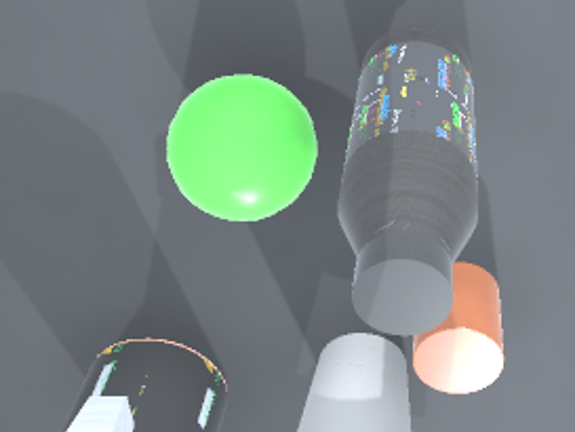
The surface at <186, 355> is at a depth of 48cm.
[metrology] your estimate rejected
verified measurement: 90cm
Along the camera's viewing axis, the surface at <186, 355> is 90cm out.
